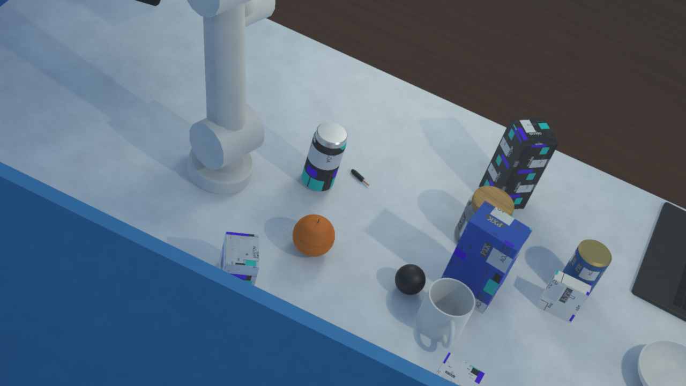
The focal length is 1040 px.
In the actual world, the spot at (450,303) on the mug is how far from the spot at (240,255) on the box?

I'd say 0.41 metres.

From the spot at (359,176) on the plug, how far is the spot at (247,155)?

Roughly 0.23 metres in a straight line.

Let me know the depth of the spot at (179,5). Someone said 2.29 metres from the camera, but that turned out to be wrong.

Looks like 2.34 metres.

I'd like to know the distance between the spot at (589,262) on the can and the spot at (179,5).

It's about 1.08 metres.

